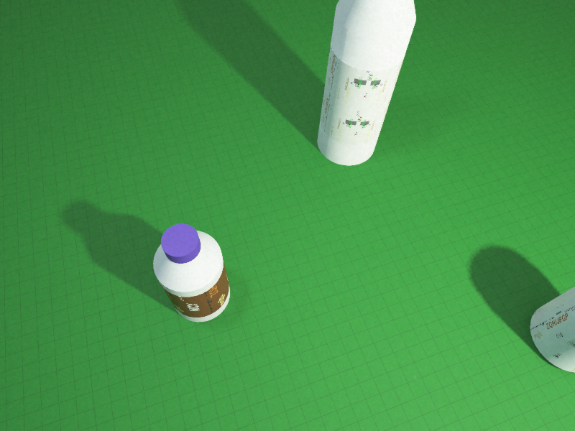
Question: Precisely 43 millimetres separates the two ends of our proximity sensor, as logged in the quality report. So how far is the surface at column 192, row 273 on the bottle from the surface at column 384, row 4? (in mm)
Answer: Approximately 282 millimetres.

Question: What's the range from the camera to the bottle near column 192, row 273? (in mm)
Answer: I'd estimate 351 millimetres.

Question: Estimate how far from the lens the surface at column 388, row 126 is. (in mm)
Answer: Estimated at 576 millimetres.

